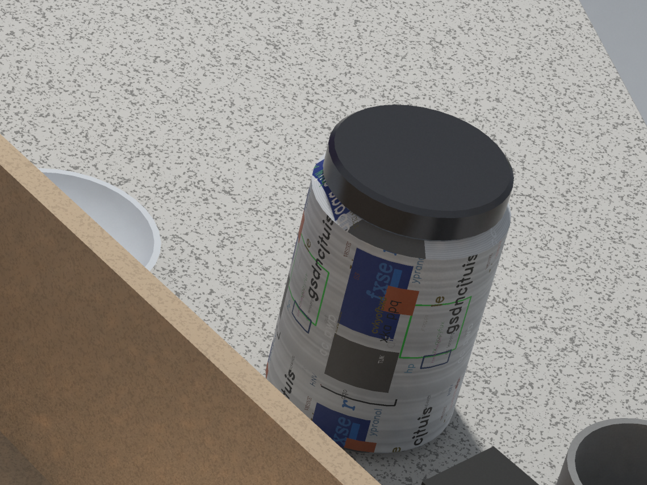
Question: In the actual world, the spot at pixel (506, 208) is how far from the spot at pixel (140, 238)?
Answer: Measured point to point, the spot at pixel (506, 208) and the spot at pixel (140, 238) are 18.7 centimetres apart.

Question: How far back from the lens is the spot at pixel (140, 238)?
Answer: The camera sees the spot at pixel (140, 238) at a depth of 106.3 centimetres.

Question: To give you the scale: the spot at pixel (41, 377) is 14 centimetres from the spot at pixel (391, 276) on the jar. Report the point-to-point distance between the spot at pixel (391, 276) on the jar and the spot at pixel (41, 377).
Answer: Measured point to point, the spot at pixel (391, 276) on the jar and the spot at pixel (41, 377) are 14 centimetres apart.

